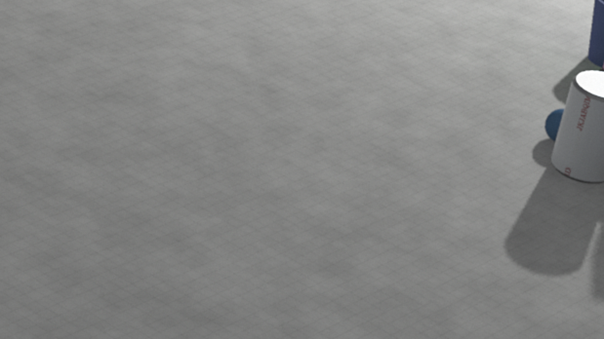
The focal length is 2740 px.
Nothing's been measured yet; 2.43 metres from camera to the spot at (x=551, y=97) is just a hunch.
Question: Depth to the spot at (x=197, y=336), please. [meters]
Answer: 2.64 metres

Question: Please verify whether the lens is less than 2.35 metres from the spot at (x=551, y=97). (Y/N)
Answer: N

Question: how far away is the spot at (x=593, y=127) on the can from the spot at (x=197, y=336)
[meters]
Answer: 0.64 metres

